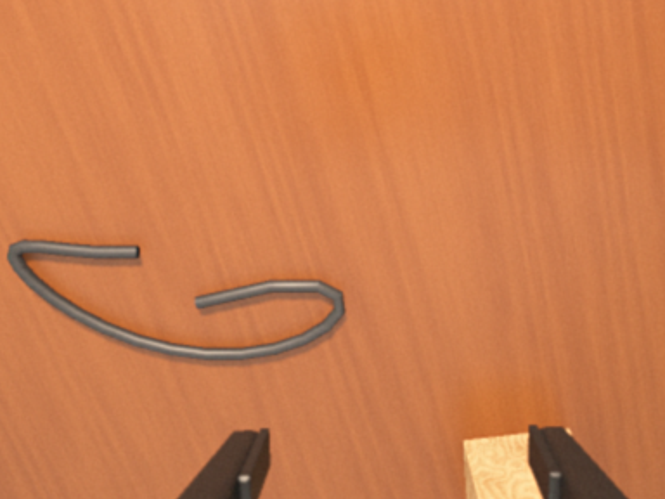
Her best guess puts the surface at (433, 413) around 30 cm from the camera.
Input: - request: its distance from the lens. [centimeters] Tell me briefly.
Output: Along the camera's viewing axis, the surface at (433, 413) is 31.7 cm out.
